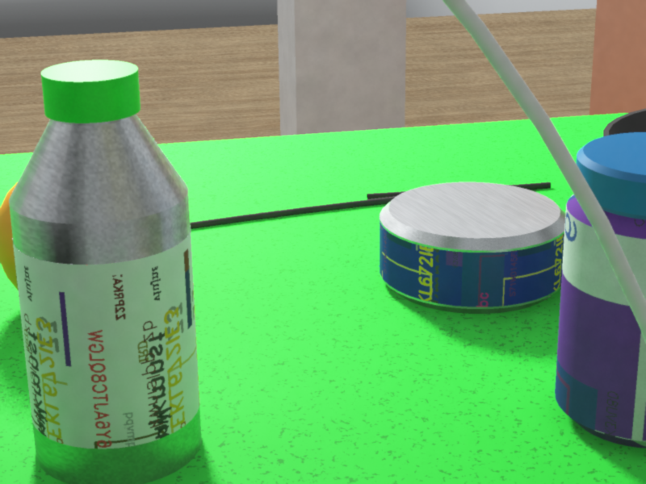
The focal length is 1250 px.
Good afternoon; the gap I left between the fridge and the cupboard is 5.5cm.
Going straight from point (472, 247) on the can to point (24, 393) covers 19.2cm.
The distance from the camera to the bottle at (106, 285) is 38.6cm.
